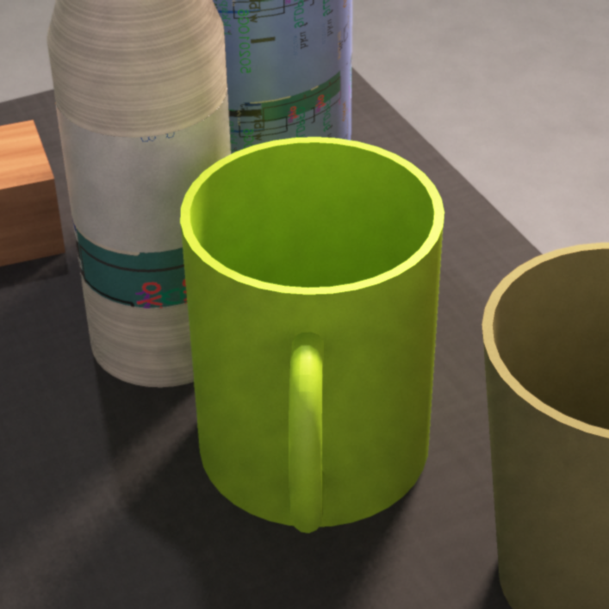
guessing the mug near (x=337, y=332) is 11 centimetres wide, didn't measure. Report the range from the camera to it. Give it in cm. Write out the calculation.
Actual span ≈ 8.1 cm
Endpoints: (190, 335), (435, 335)
Span in pixels = 435 - 190 = 245 px
Focal length ≈ 1420 px
Distance = focal length × actual span / span in pixels = 1420 × 8.1 / 245 = 46.9 cm
